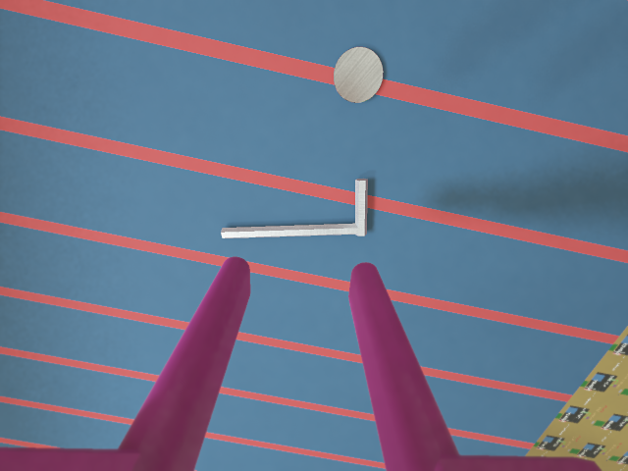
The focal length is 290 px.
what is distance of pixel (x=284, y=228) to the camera 16.3 cm
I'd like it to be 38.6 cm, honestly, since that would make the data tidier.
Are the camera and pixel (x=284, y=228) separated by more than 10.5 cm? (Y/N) Y
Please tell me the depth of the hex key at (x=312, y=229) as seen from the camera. 16.1 cm
